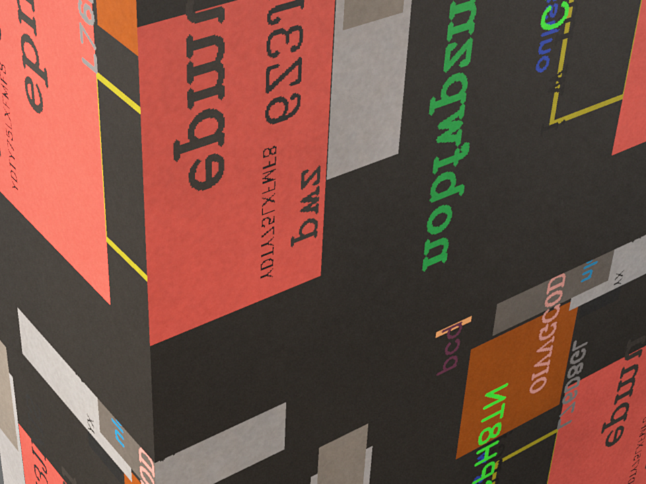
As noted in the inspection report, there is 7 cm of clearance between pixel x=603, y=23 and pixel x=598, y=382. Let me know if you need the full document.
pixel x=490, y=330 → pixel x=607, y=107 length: 4 cm.
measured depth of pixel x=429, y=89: 16 cm.
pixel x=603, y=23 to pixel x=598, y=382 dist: 7 cm.
